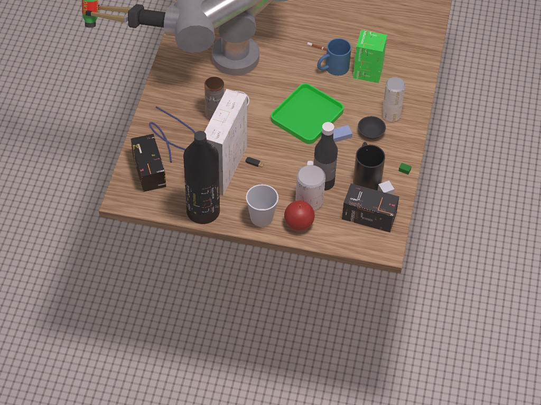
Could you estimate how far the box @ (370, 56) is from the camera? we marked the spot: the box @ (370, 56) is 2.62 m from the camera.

2.62 m

